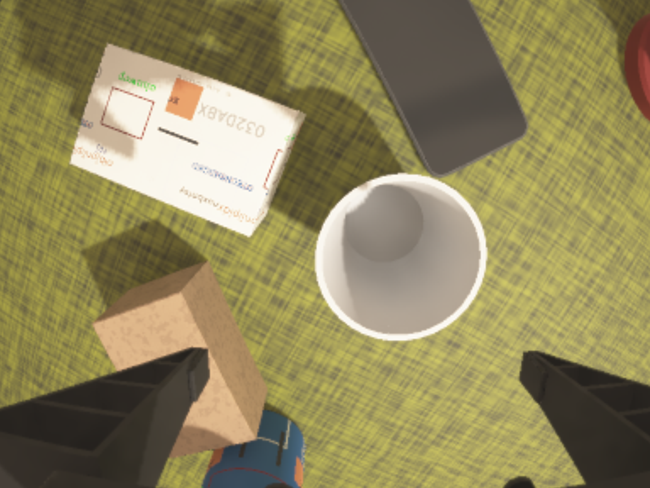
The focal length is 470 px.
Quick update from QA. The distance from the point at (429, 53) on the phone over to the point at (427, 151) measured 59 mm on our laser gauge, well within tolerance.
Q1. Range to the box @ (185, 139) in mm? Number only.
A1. 220

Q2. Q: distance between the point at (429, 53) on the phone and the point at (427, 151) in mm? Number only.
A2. 59

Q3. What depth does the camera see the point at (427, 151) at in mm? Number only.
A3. 271

